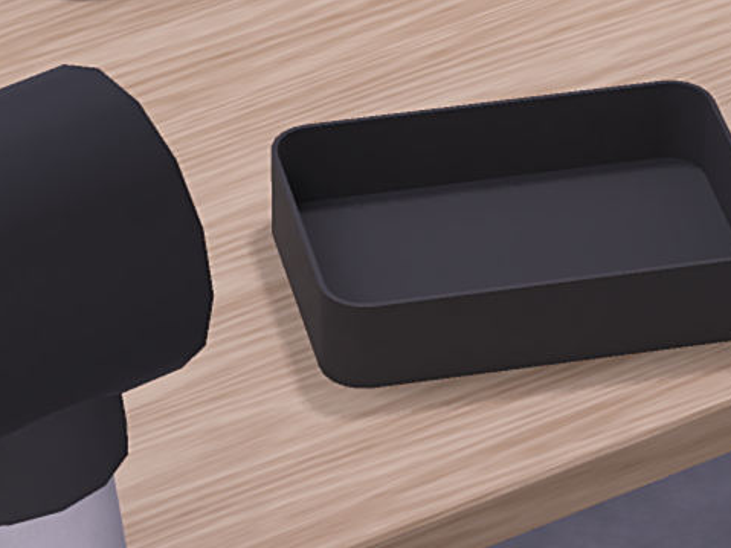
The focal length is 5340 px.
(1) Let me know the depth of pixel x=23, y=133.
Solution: About 1.7 meters.
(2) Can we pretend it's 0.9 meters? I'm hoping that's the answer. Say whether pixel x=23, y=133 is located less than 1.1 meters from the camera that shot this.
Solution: No.
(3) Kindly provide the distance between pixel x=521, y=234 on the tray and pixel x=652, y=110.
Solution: About 0.1 meters.
